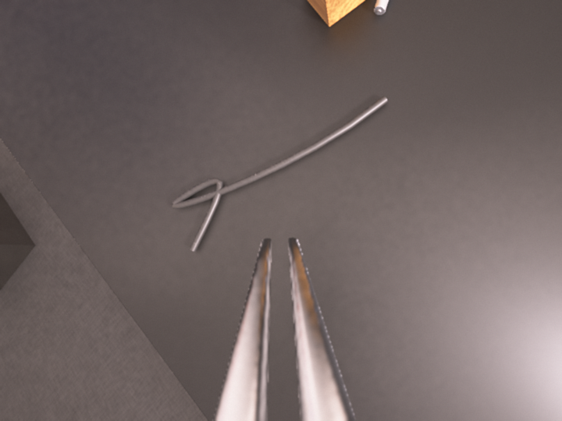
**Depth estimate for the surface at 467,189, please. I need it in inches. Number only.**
8.9

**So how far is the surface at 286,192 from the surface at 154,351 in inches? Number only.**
48

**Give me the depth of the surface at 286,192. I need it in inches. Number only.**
10.5

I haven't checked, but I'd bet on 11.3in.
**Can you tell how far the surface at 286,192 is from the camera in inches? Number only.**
10.5

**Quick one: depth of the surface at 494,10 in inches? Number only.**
9.4

